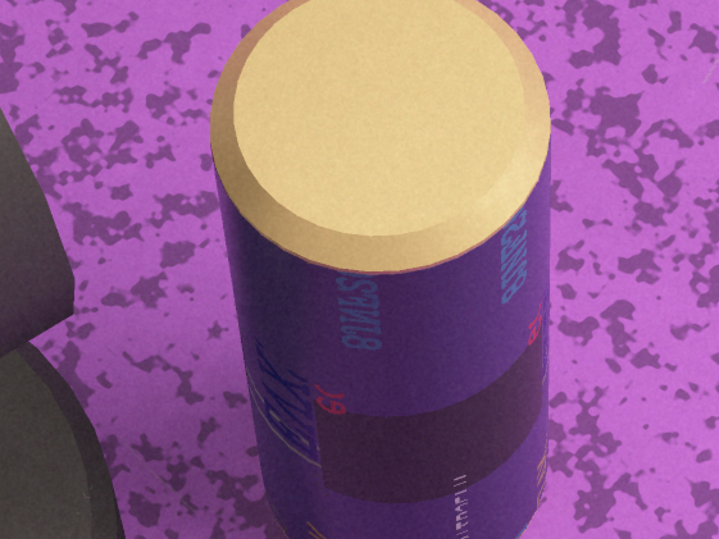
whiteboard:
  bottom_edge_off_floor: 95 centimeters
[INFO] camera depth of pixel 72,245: 72 centimeters
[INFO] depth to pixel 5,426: 66 centimeters
